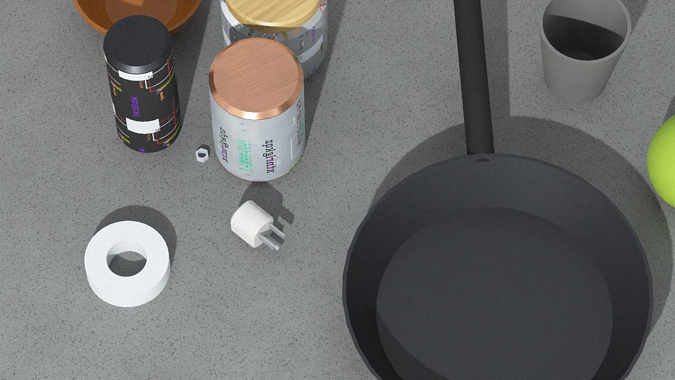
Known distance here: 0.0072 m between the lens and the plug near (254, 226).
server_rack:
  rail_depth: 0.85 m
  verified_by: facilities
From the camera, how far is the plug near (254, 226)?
About 1.85 m, going by the photo. Is 0.0072 m a typo?
